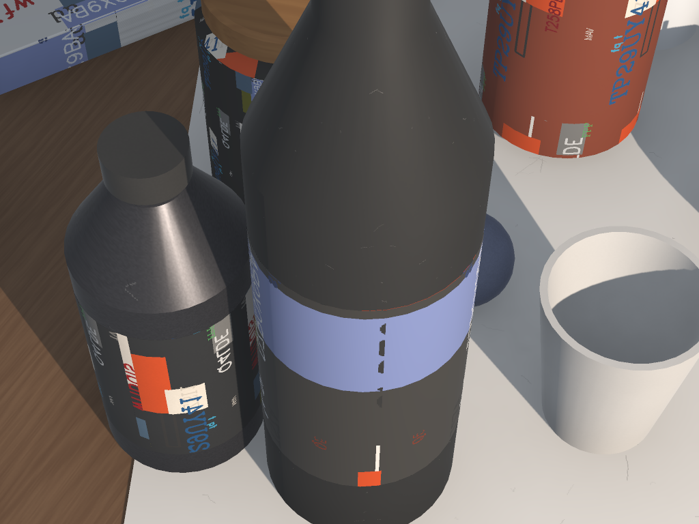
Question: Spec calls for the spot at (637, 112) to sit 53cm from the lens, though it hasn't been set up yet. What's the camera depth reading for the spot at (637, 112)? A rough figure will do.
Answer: 64cm.

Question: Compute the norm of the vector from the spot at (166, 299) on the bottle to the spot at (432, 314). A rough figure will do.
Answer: 9cm.

